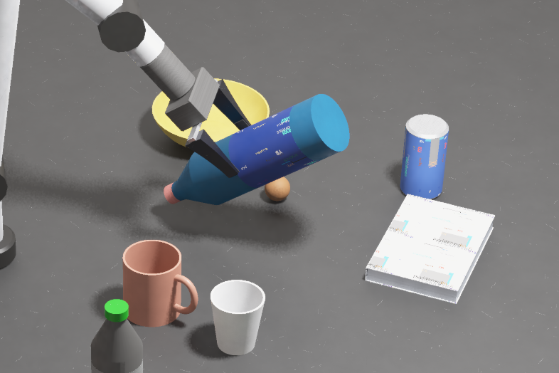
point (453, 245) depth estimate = 2.9 m
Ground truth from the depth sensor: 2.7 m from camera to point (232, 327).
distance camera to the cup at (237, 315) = 2.7 m
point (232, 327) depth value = 2.7 m
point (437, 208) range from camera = 3 m
